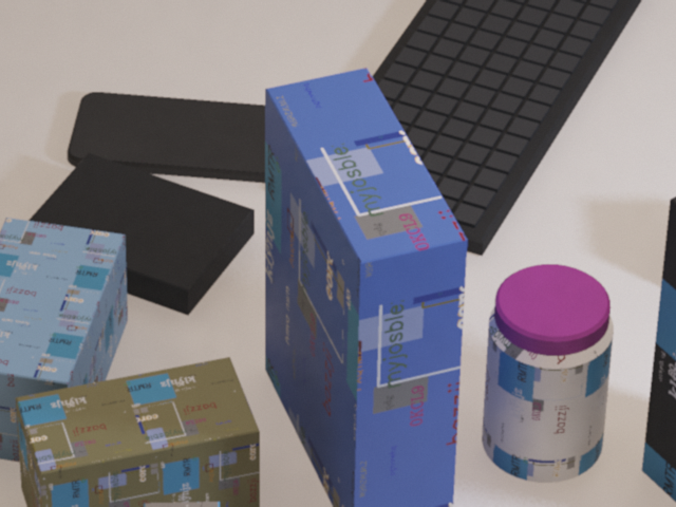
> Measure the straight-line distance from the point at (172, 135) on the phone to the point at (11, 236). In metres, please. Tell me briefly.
approx 0.2 metres
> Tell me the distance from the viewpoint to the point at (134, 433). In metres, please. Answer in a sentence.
The point at (134, 433) sits about 1.89 metres away.
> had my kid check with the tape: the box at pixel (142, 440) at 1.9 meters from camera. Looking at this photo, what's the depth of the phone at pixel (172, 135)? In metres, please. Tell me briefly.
Depth: 2.21 metres.
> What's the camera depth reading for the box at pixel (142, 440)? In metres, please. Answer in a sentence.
It's 1.9 metres, as stated.
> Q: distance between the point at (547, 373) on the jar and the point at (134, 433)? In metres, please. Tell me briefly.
0.24 metres
